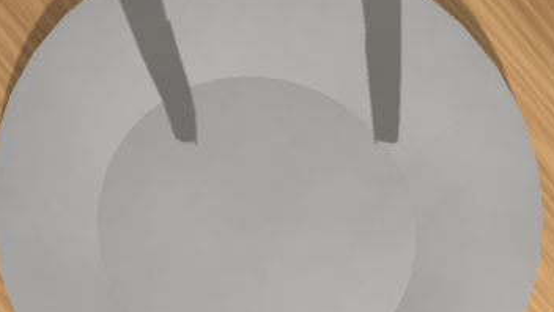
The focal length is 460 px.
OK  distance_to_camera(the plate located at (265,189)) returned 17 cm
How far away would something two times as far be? That comes to 34 cm.
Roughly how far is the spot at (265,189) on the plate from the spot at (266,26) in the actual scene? 6 cm
